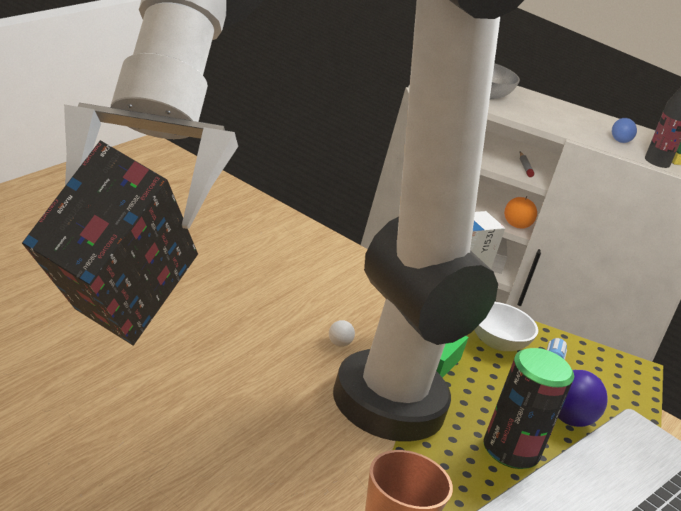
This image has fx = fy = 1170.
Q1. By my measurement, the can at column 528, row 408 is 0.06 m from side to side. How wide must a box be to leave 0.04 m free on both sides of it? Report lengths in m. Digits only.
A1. 0.14

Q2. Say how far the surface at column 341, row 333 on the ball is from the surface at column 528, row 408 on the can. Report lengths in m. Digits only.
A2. 0.24

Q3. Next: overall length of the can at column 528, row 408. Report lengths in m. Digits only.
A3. 0.13

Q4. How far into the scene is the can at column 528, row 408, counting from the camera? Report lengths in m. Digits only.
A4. 1.15

